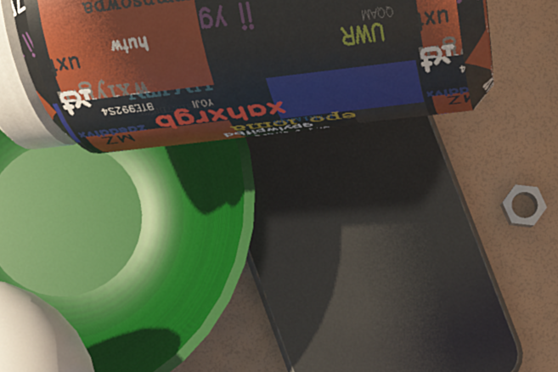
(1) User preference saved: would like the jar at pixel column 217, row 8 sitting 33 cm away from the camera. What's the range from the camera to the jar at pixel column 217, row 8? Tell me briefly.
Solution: About 31 cm.
